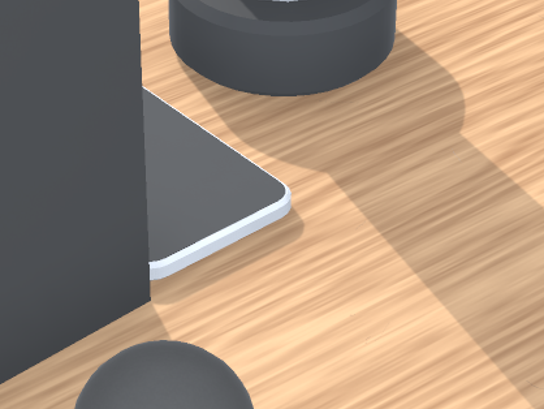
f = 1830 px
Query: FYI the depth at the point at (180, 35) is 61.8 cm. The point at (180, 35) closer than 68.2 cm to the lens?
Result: yes
